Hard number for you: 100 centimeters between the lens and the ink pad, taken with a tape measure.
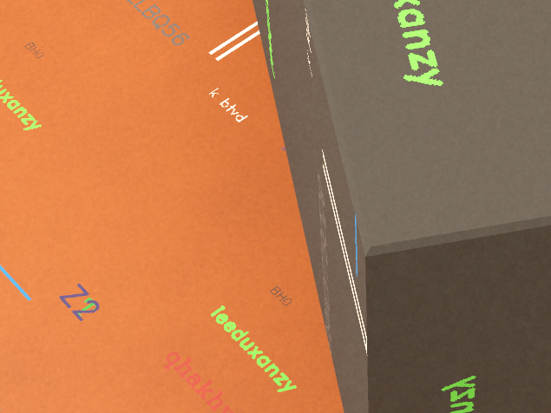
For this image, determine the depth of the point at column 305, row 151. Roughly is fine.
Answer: 30 centimeters.
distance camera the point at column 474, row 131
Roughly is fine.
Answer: 24 centimeters.
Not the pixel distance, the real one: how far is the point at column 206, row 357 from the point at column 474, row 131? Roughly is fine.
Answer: 9 centimeters.
